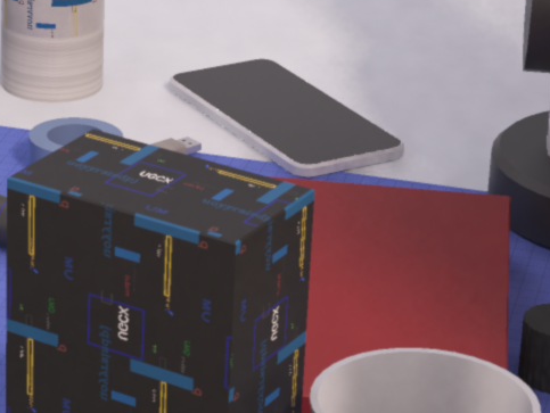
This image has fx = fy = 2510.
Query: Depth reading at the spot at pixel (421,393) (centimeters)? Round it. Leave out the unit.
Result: 100
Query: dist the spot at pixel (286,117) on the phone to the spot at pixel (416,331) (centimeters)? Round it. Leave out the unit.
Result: 32
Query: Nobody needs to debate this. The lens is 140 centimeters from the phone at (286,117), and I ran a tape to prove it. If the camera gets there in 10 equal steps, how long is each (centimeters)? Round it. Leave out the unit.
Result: 14
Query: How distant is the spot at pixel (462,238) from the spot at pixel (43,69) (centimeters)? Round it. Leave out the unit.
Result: 32
